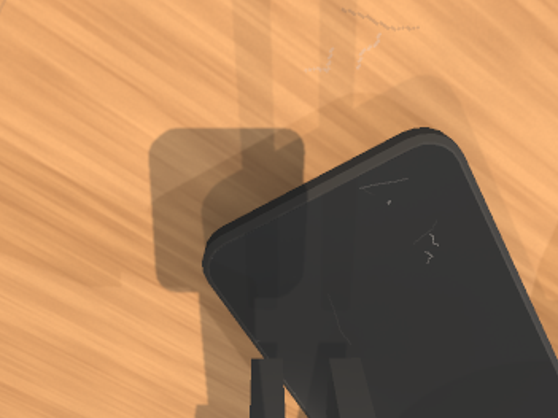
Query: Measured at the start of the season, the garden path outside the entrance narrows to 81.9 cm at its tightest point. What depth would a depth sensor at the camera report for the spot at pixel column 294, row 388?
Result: 14.1 cm.
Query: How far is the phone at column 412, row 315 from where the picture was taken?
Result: 13.1 cm.
